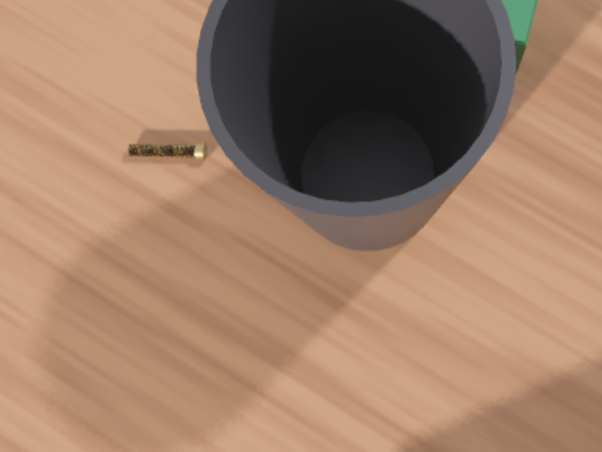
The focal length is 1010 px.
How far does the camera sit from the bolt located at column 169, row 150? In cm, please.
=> 31.7 cm
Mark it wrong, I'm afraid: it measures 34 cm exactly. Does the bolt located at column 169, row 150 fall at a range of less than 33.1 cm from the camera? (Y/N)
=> N
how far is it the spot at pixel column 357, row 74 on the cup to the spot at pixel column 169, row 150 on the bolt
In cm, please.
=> 7.2 cm
